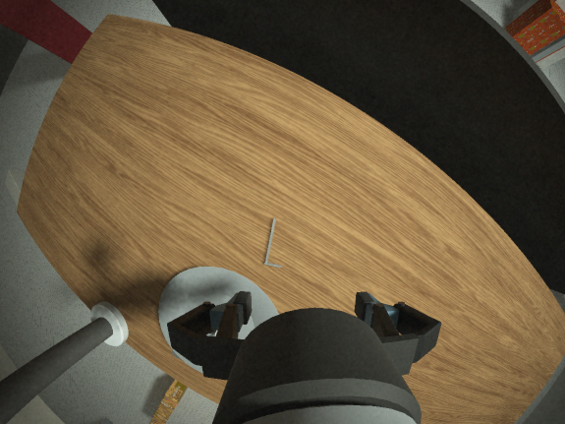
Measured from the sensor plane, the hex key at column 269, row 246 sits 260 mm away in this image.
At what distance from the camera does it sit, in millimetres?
260 mm
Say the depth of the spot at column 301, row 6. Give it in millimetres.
238 mm
